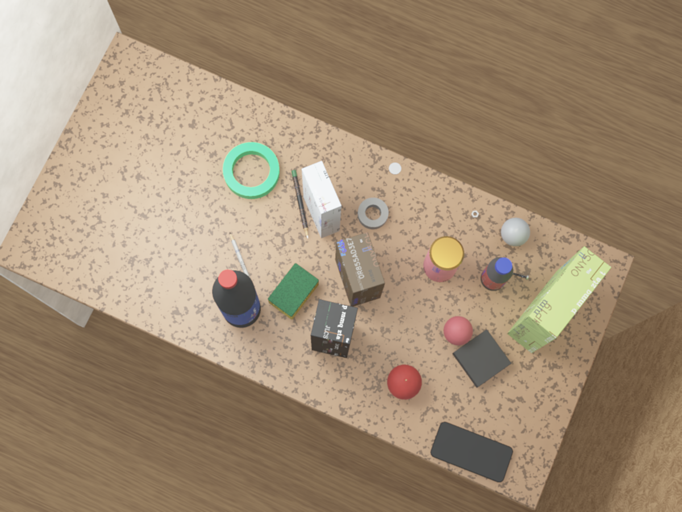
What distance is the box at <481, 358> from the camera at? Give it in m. 1.93 meters
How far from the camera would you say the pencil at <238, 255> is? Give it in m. 1.98 meters
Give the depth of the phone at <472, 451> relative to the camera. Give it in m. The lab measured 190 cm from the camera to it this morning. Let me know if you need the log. 1.9 meters
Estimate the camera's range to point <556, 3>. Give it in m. 2.99 meters
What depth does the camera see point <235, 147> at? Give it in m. 2.03 meters
